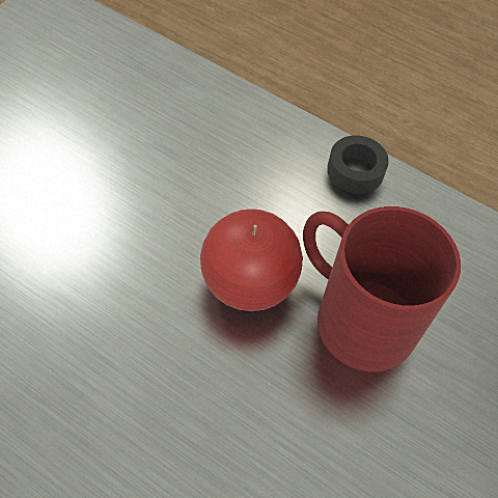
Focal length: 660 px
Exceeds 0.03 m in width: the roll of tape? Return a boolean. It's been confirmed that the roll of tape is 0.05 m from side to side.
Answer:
true
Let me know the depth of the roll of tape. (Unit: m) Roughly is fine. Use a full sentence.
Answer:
Measured from the camera, the roll of tape is 0.56 m away.
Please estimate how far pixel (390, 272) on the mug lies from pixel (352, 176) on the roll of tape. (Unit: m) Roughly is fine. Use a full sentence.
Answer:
From pixel (390, 272) on the mug to pixel (352, 176) on the roll of tape it is 0.1 m.
